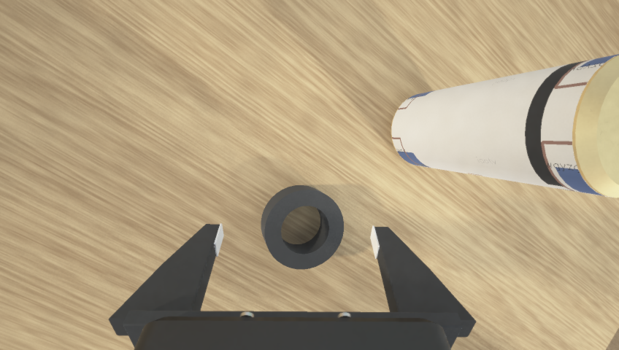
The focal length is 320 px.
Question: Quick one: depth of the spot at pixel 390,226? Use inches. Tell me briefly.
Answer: Somewhere near 9.7 in.

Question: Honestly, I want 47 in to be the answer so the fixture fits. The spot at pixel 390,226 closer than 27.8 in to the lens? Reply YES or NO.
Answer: YES

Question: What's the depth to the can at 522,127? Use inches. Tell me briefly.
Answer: Roughly 5.2 in from the viewpoint.

